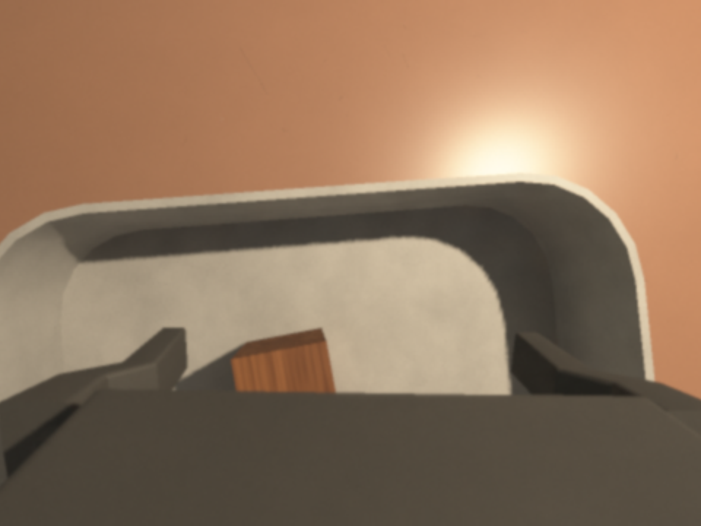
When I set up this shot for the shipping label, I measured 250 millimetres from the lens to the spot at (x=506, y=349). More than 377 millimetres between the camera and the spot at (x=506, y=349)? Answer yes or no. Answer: no
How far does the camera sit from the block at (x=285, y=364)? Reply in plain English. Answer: 185 millimetres.
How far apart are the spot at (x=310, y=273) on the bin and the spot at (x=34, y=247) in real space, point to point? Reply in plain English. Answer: 132 millimetres
